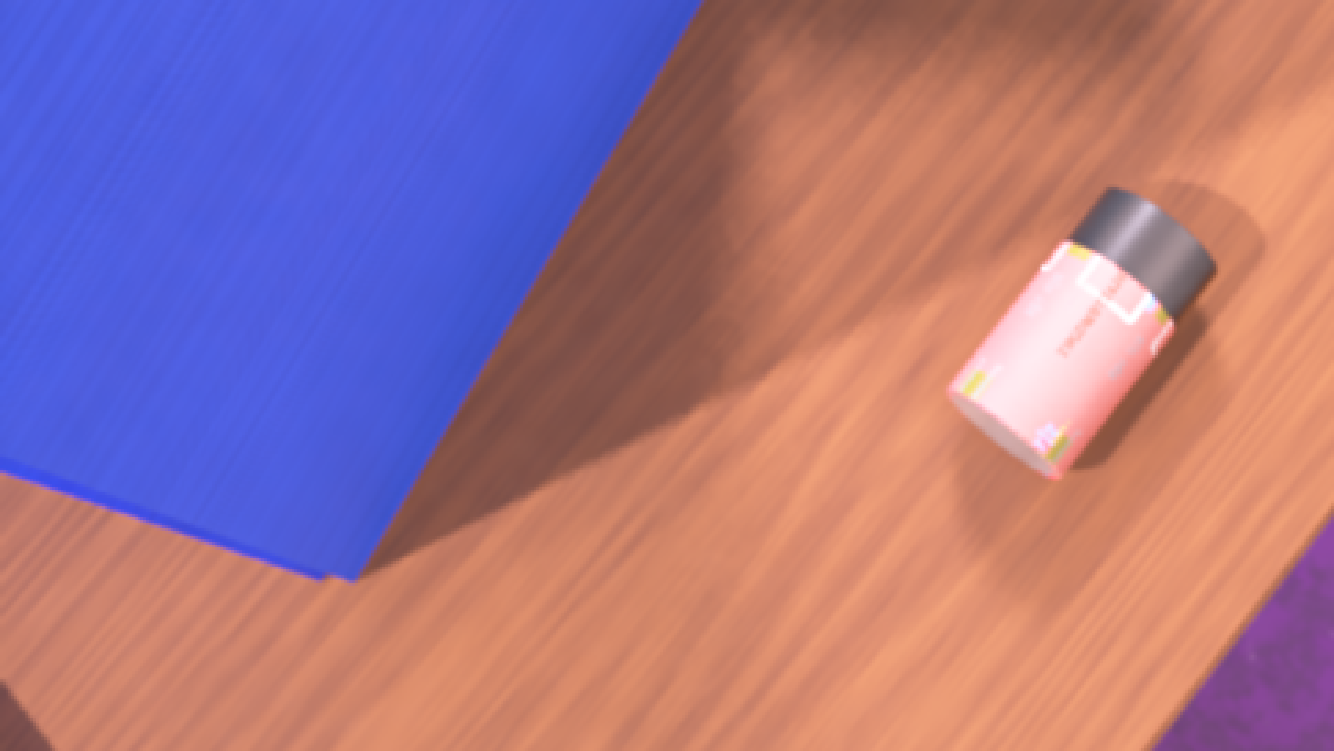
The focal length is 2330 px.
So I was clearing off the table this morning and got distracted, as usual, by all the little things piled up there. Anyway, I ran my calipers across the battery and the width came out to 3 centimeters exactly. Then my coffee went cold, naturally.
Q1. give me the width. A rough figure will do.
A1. 3 centimeters

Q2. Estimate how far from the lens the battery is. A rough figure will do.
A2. Approx. 49 centimeters

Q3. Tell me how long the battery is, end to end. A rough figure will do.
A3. Approx. 6 centimeters

